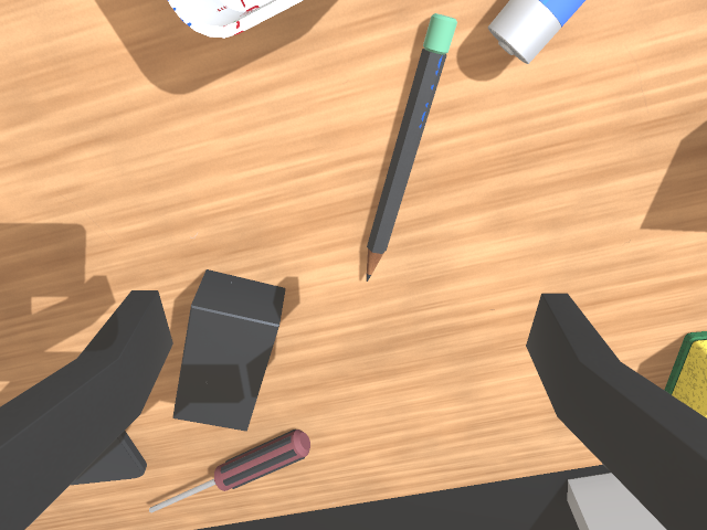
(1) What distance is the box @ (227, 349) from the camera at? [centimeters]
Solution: Somewhere near 23 centimetres.
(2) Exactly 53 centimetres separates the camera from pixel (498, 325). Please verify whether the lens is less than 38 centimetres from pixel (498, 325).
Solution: No
